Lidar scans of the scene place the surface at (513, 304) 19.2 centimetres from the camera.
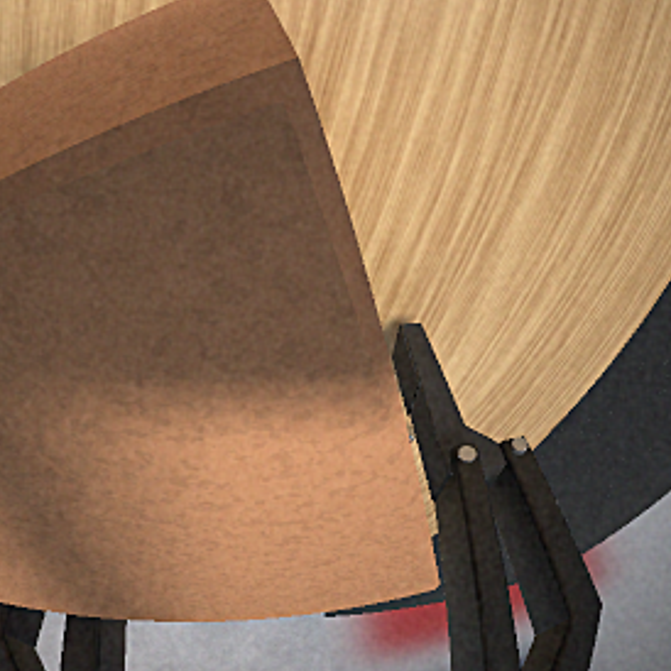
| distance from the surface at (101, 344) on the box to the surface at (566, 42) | 15.4 centimetres |
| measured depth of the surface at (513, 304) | 19.2 centimetres |
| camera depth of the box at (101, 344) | 1.9 centimetres |
